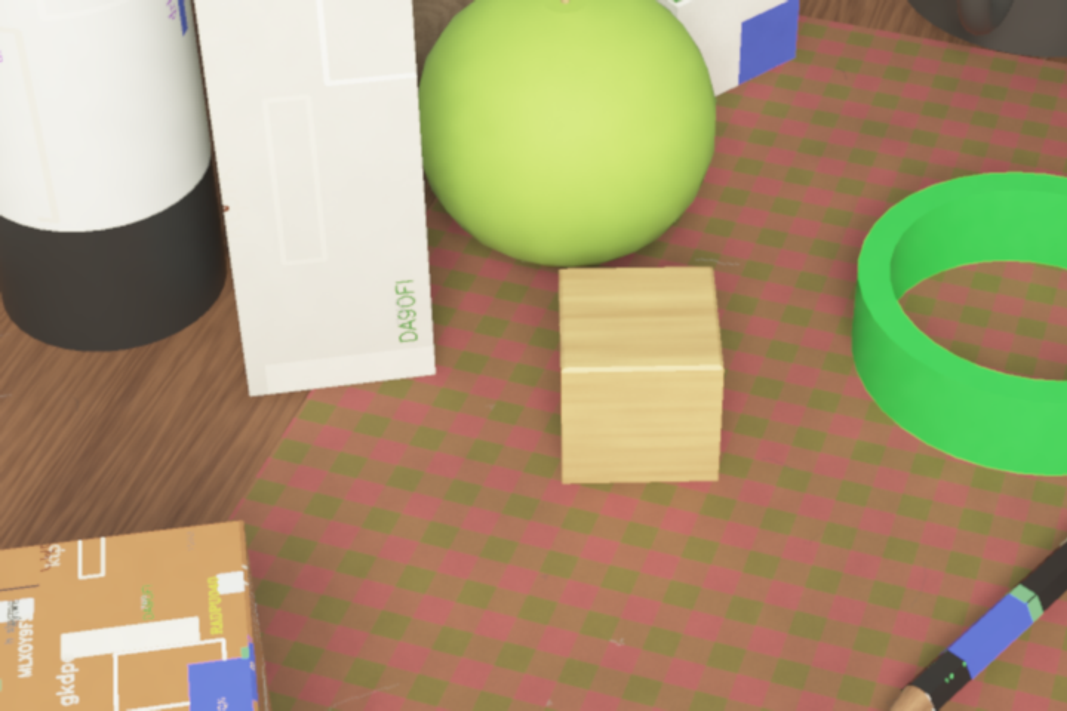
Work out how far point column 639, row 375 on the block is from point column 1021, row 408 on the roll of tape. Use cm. 9.3 cm.
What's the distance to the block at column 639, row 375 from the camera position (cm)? 51 cm.
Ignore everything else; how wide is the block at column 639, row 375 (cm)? 3.8 cm.
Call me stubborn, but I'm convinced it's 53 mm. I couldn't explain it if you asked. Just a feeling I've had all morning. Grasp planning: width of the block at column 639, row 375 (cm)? 3.8 cm.
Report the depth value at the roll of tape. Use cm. 52.4 cm.
